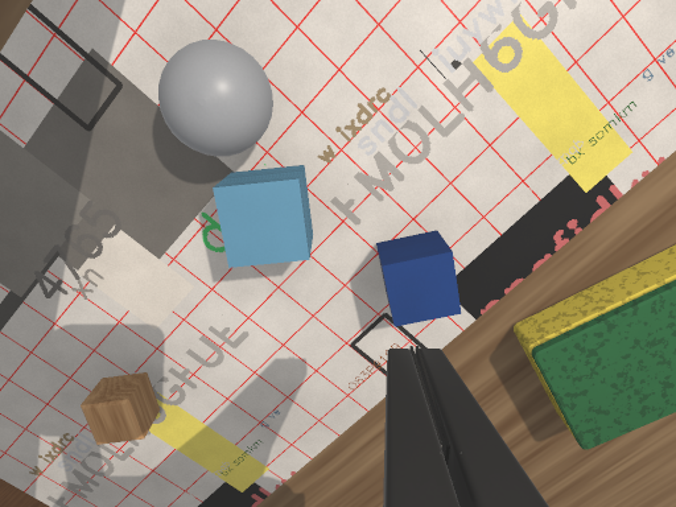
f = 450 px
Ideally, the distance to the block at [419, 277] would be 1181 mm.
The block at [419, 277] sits 191 mm from the camera.
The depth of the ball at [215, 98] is 154 mm.
